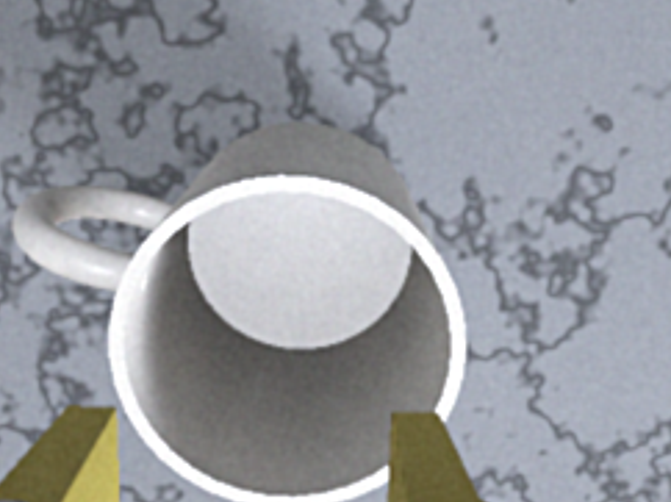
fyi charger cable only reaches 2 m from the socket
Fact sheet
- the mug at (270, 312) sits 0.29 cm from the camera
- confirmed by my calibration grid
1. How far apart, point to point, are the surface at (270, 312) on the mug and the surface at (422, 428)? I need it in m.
approx 0.15 m
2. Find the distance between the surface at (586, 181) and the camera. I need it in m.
About 0.279 m from the camera.
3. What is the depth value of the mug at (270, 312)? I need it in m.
I think there's been a mix-up: it looks like 0.286 m, not 0.29 cm.
